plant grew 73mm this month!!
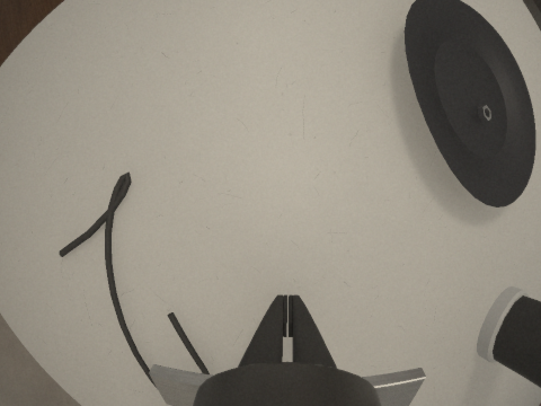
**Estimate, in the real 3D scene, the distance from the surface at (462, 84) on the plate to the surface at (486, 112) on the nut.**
34mm

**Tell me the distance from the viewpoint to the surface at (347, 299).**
148mm

